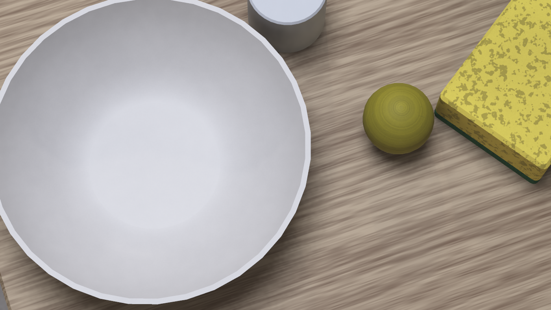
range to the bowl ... 82.1 cm
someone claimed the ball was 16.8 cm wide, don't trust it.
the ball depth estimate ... 79 cm
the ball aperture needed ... 3.9 cm
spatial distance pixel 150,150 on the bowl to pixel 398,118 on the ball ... 14.3 cm
